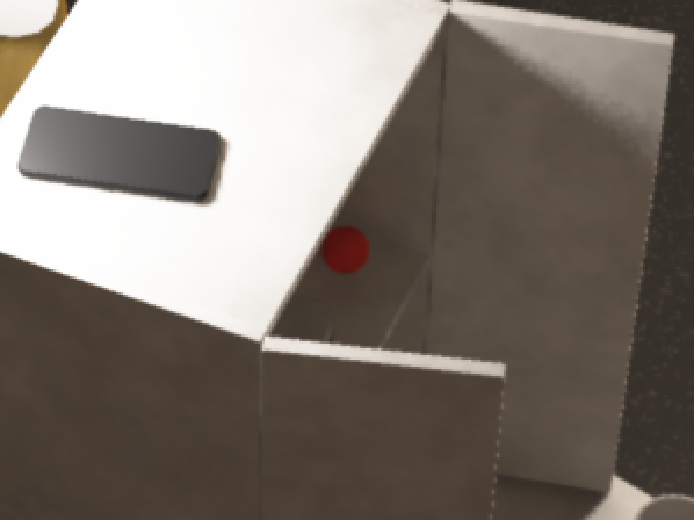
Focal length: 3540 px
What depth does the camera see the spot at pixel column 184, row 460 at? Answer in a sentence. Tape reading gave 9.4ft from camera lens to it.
The spot at pixel column 184, row 460 sits 9.4ft from the camera.
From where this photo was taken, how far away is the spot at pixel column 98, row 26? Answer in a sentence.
Measured from the camera, the spot at pixel column 98, row 26 is 9.5ft away.
